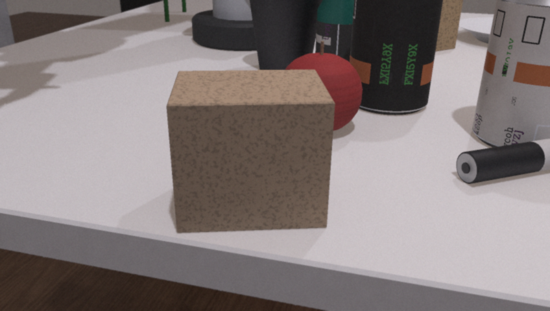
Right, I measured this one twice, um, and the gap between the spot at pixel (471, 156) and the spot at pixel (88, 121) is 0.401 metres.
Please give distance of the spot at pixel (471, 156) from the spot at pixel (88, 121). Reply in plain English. The Euclidean distance from the spot at pixel (471, 156) to the spot at pixel (88, 121) measures 0.401 metres.
